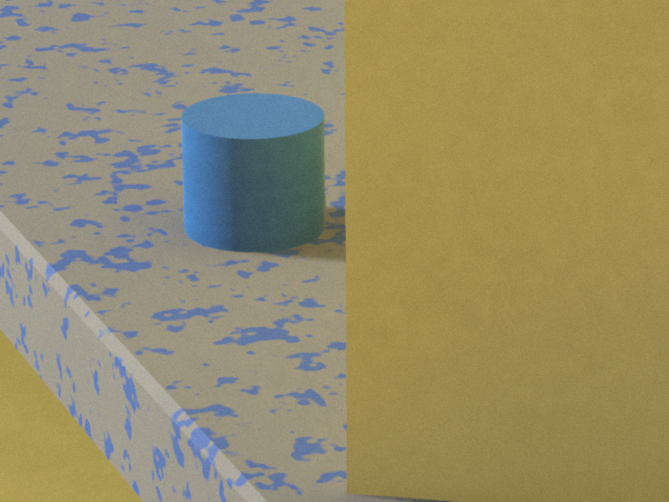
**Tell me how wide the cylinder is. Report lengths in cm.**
3.1 centimeters

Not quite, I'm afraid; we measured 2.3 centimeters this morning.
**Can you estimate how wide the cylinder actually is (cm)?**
2.3 centimeters

